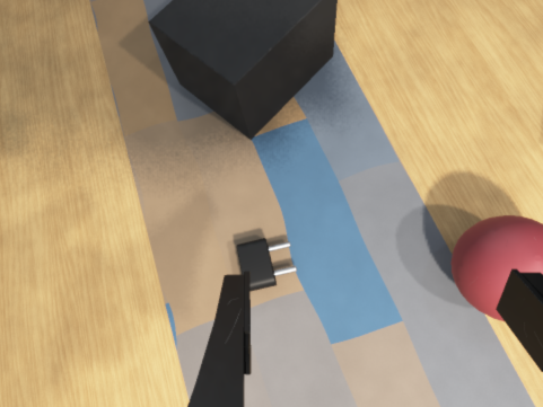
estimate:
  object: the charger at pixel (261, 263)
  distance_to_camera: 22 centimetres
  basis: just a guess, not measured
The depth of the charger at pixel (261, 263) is 30 centimetres.
